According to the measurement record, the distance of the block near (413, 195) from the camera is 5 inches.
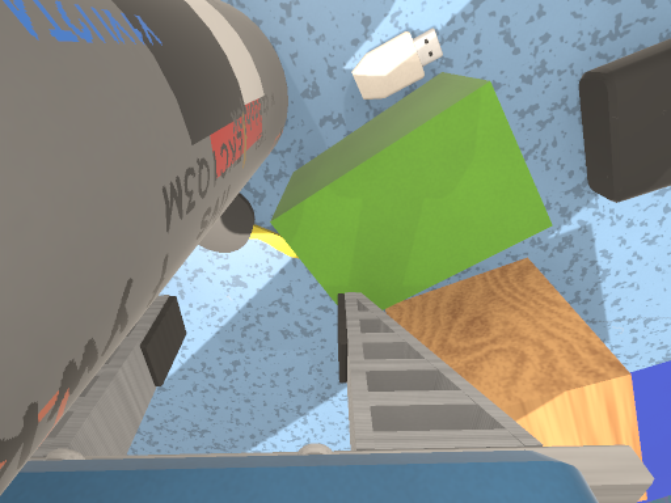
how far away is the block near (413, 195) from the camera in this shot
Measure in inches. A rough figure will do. That's 5 inches.
